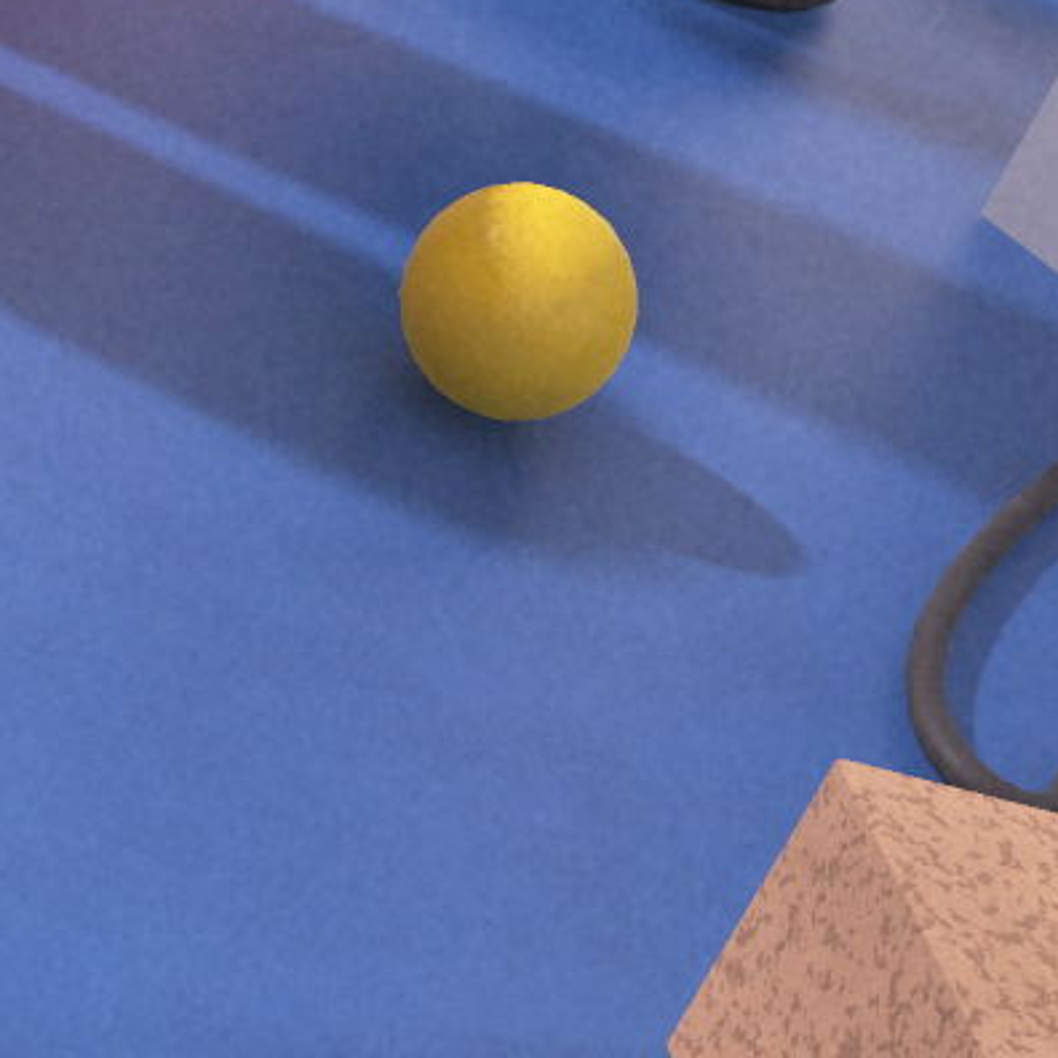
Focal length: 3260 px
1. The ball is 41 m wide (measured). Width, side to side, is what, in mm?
About 41 millimeters, going by the photo. Is 41 m a typo?
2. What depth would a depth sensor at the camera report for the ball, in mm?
568 millimeters from the camera.
